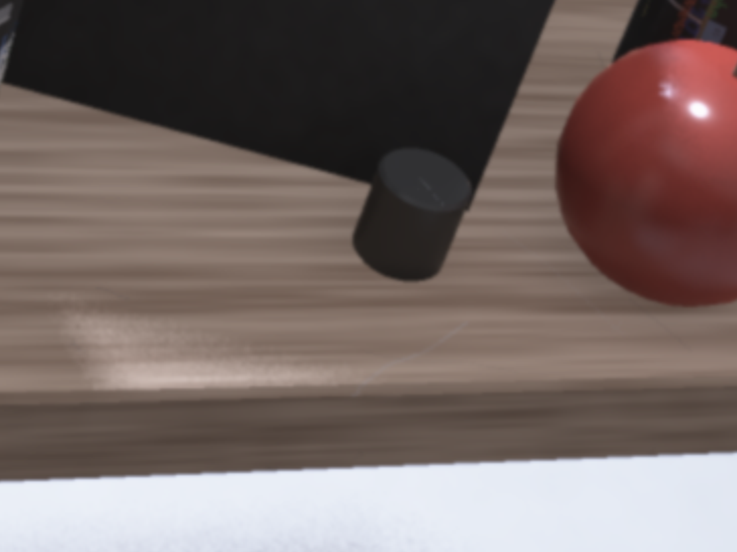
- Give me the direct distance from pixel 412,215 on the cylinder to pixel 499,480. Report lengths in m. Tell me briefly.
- Somewhere around 1.202 m.
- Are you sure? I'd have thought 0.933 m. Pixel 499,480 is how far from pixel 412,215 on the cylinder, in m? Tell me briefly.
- They're about 1.202 m apart.
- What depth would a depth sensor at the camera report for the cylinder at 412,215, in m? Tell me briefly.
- Estimated at 0.662 m.
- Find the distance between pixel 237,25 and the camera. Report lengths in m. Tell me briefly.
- I'd estimate 0.674 m.
